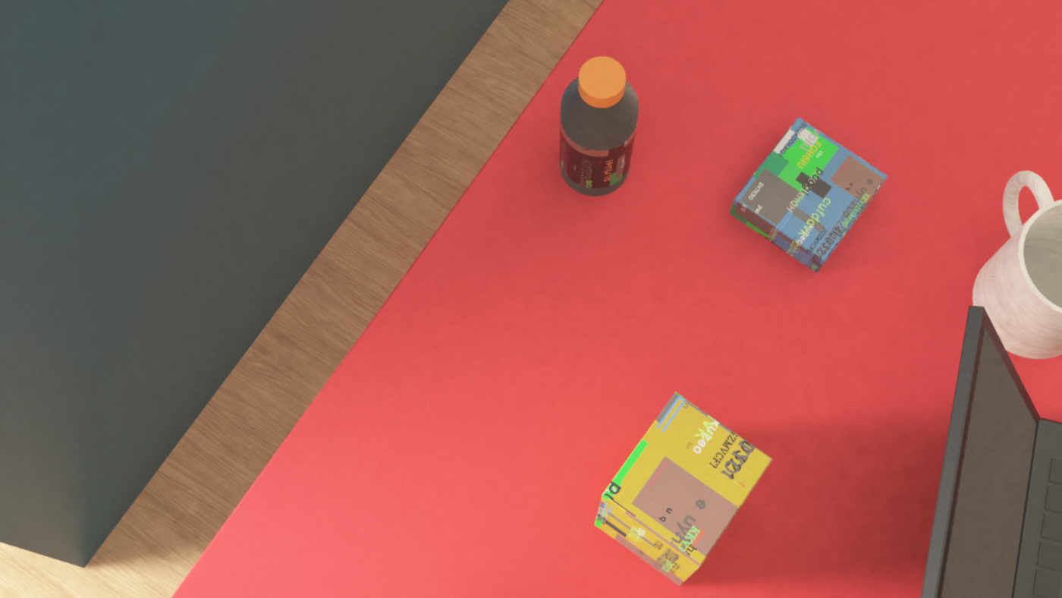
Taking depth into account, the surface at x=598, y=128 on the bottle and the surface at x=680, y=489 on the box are 244 mm apart.
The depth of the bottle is 821 mm.
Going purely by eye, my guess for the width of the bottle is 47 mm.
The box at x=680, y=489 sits 726 mm from the camera.
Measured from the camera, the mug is 818 mm away.
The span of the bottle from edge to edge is 50 mm.
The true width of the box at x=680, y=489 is 68 mm.
